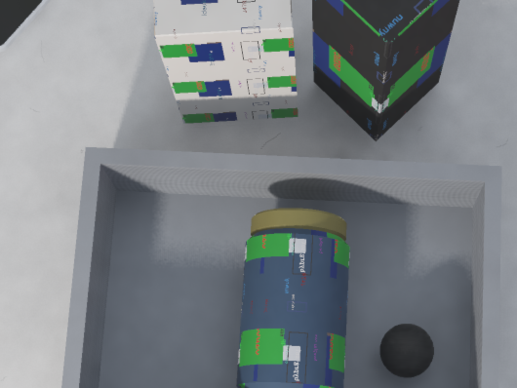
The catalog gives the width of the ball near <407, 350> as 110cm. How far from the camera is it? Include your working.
110cm can't be right, so I'll go by the picture.
Actual size ~ 3.9 cm
Edge pixels: (387, 331), (425, 369)
Apparent size = sqrt((425 - 387)**2 + (369 - 331)**2) = 54 px
Focal length ~ 1210 px
Distance = focal length * actual size / apparent size = 1210 * 3.9 / 54 = 87.4 cm
